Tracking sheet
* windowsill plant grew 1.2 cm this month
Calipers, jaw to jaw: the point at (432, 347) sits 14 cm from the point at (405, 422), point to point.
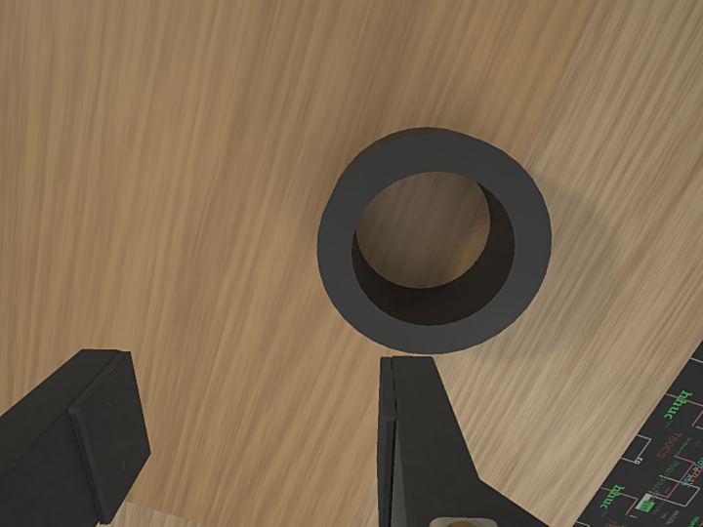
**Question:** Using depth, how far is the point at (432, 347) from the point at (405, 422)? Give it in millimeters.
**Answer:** 140

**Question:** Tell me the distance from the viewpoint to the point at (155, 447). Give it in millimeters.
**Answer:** 264

